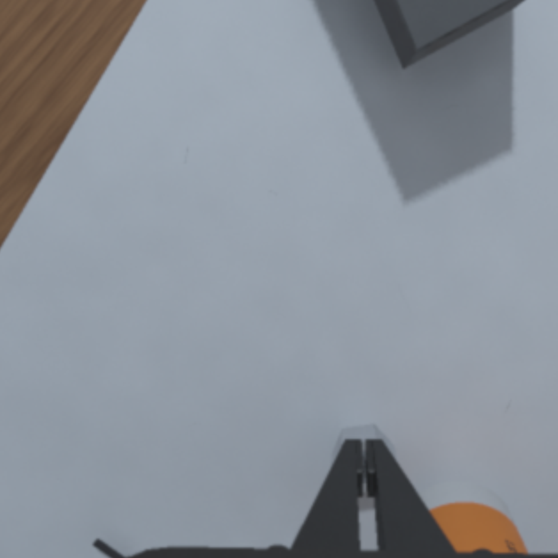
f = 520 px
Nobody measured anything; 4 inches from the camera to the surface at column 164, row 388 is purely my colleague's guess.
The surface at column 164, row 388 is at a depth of 9 inches.
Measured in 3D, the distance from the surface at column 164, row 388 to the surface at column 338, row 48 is 6 inches.
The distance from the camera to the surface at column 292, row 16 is 8 inches.
